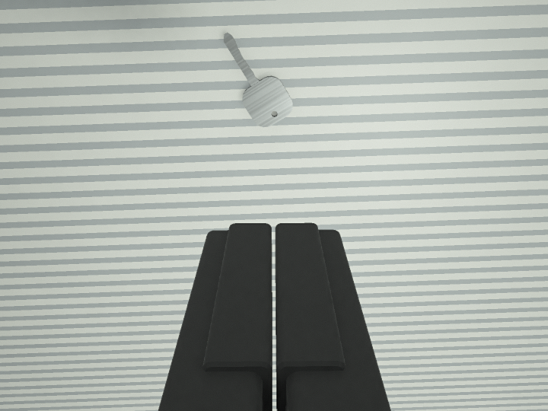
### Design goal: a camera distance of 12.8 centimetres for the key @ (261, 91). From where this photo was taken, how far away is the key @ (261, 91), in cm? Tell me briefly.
The range from the camera to the key @ (261, 91) is 23.6 centimetres.

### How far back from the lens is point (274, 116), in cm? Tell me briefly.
Seen from the camera, point (274, 116) lies at a depth of 24.6 centimetres.

